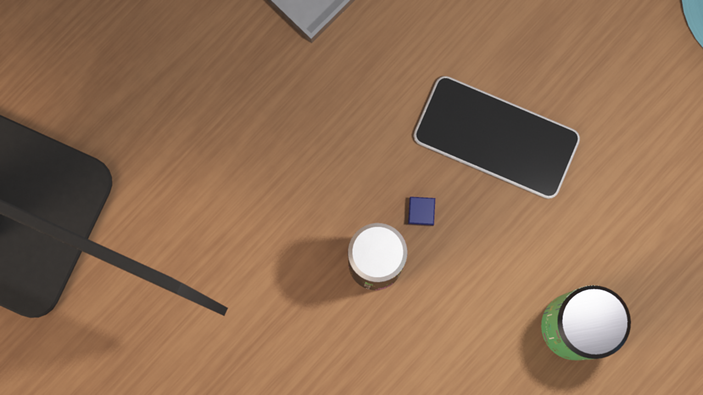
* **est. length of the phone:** 15 cm
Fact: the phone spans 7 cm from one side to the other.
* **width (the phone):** 7 cm
